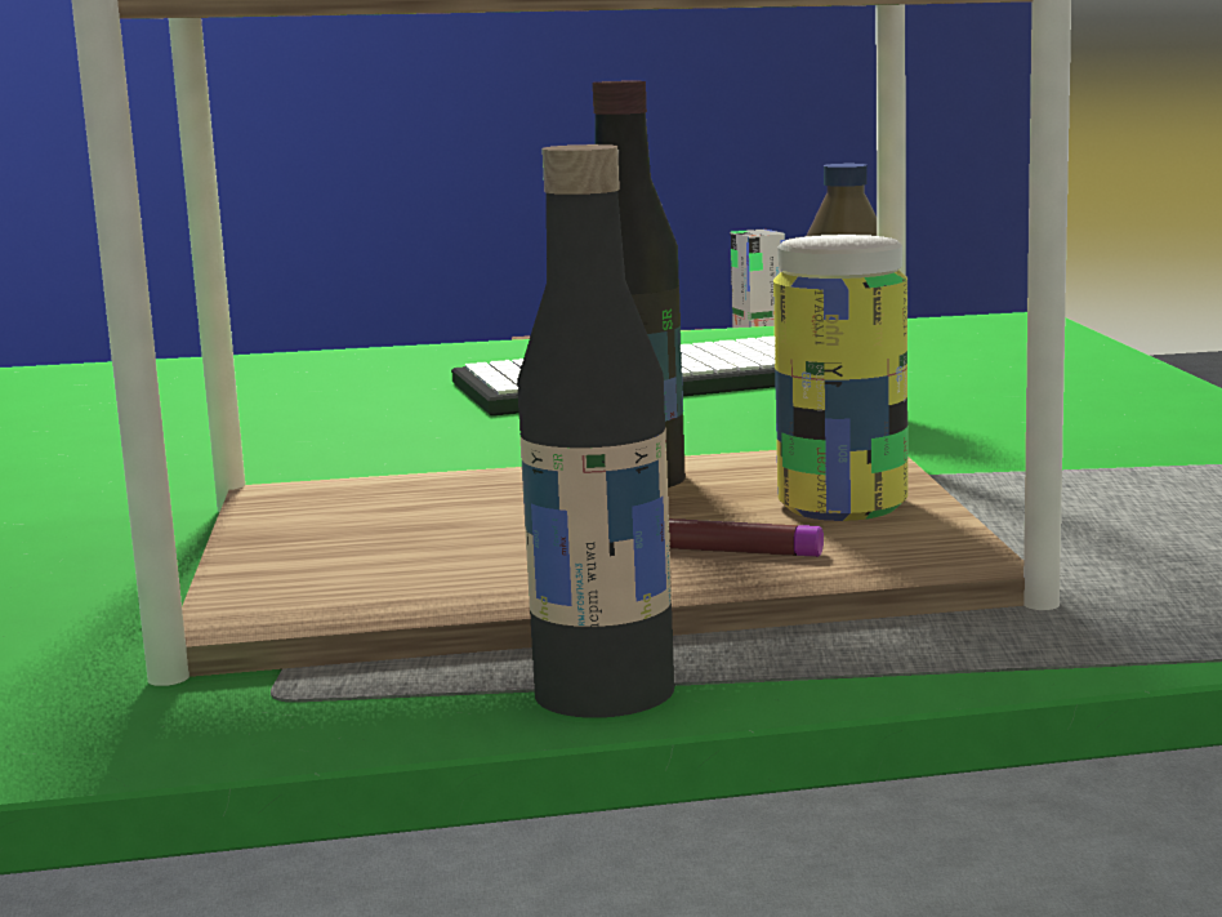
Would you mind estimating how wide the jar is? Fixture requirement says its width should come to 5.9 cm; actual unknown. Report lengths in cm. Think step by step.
Distance from the camera ≈ 95.4 cm
Opposite edges: (775, 377), (906, 377)
Size in pixels = 906 - 775 = 131 px
Focal length ≈ 1780 px
Physical size = distance from the camera · size in pixels / focal length = 95.4 · 131 / 1780 = 7.0 cm
